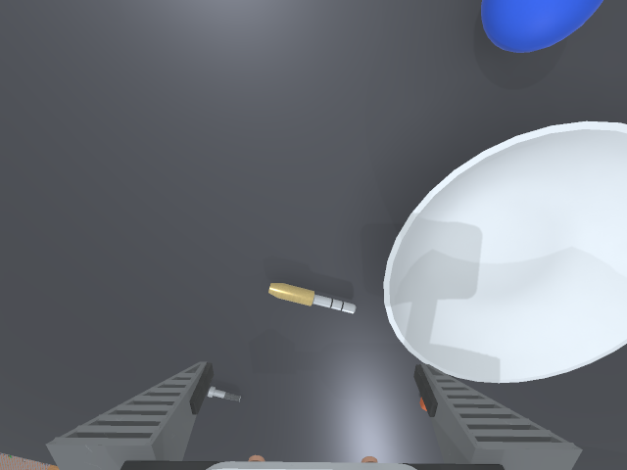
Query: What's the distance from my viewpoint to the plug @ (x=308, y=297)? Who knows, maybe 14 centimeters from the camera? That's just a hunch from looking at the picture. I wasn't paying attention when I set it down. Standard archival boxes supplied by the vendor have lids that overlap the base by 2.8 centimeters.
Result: 17.9 centimeters
